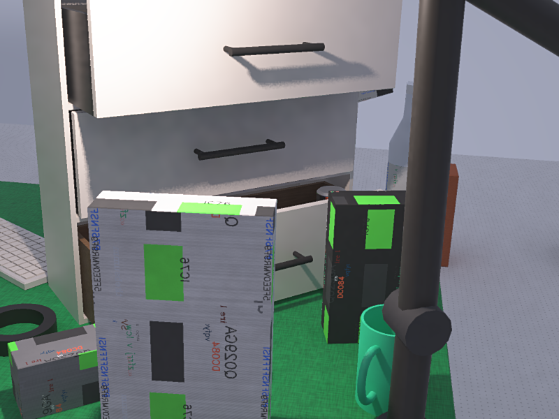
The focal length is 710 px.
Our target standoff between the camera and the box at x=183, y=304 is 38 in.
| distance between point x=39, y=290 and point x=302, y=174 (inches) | 18.5 |
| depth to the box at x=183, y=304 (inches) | 29.9 |
